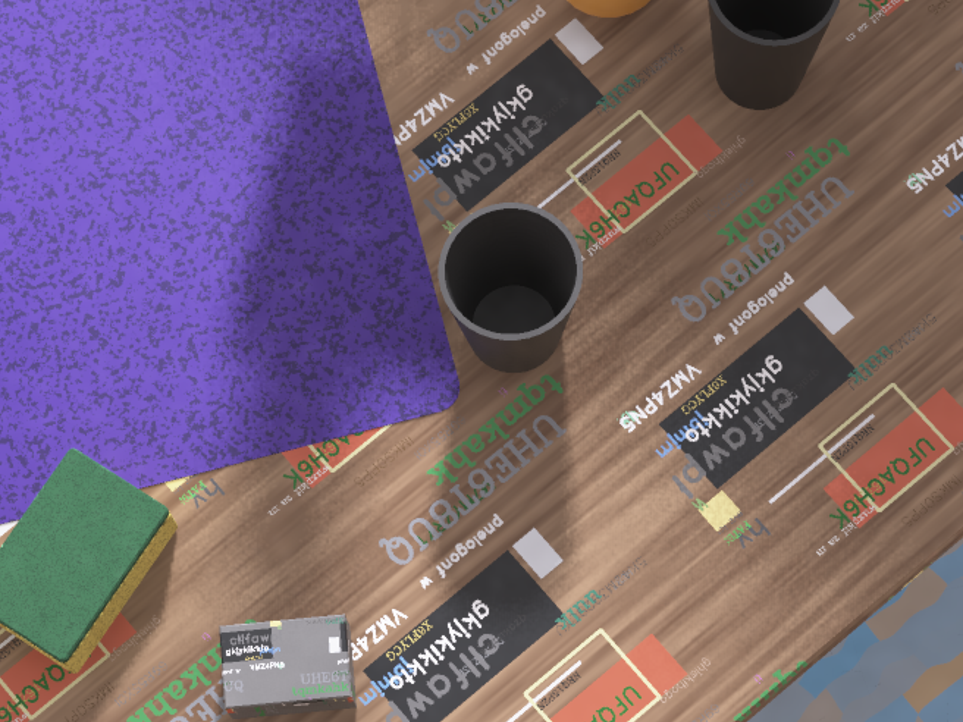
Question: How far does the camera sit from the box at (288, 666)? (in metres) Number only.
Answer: 1.27

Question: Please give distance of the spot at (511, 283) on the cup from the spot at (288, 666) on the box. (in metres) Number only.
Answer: 0.23

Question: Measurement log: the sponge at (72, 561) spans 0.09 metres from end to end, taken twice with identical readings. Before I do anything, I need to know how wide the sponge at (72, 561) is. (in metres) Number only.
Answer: 0.06

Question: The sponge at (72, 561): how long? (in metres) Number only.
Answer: 0.09

